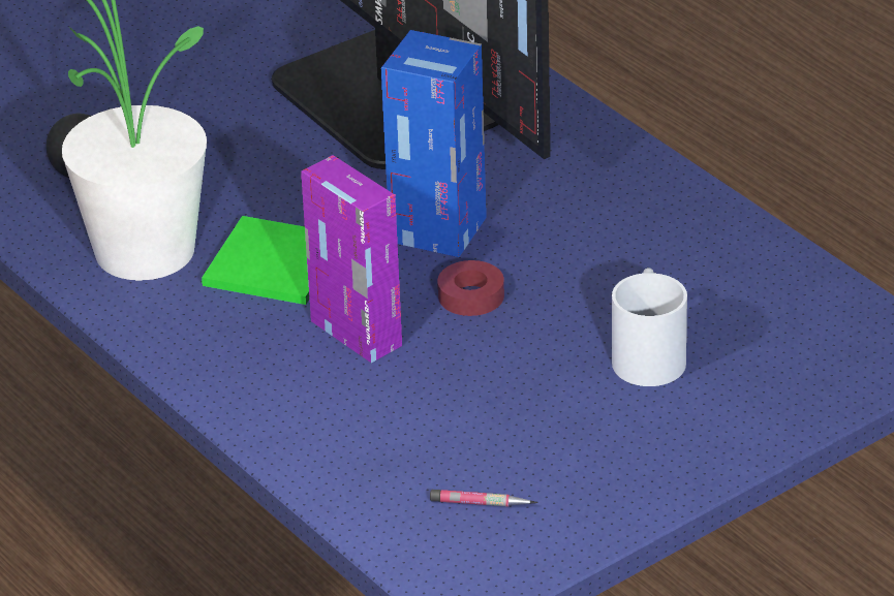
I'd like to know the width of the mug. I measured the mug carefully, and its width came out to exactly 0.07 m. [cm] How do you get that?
True size = 7.0 cm (from the question)
Answer: 7.0 cm
